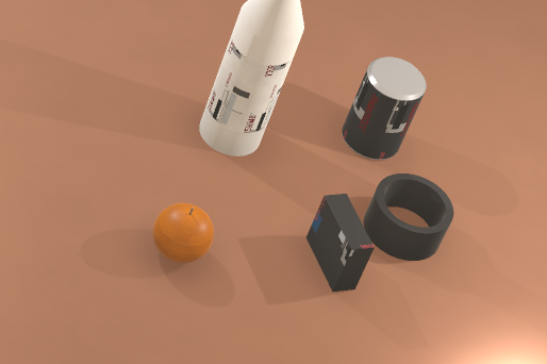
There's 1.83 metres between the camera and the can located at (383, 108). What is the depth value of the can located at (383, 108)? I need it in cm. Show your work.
Distance = 183.0 cm (as stated)
There's nothing to calculate: the depth is 183.0 cm.
